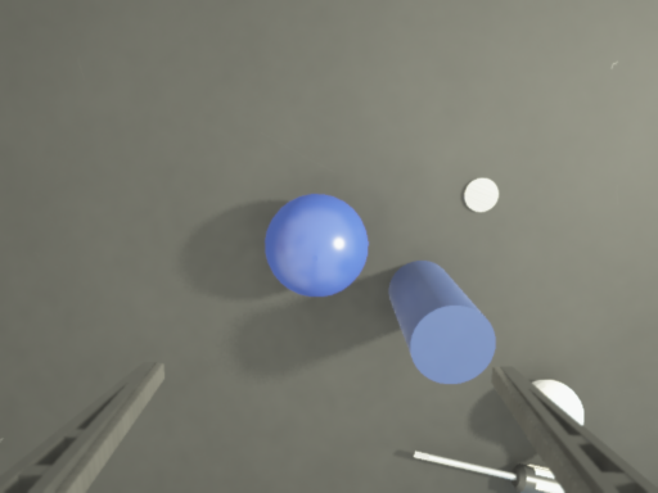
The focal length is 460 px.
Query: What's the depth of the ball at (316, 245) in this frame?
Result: 9 inches
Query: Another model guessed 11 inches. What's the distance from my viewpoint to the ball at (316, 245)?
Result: 9 inches
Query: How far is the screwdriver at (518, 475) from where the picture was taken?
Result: 12.1 inches
